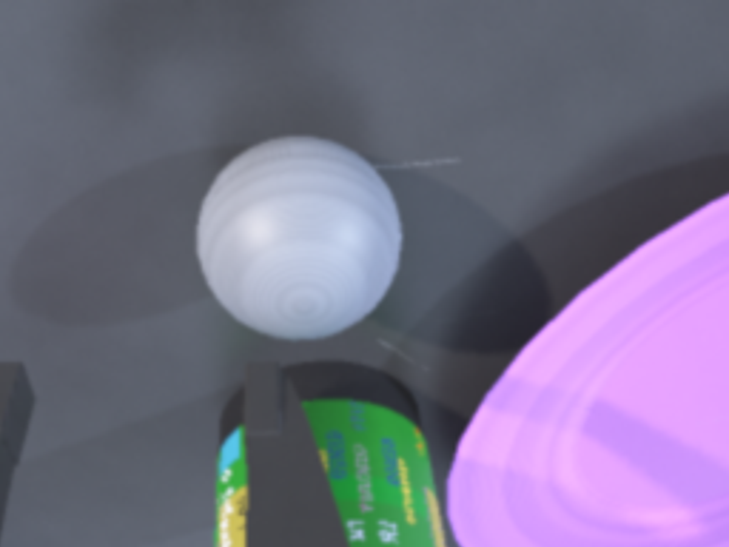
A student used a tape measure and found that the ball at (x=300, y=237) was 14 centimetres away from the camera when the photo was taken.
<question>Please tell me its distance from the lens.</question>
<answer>14 centimetres</answer>
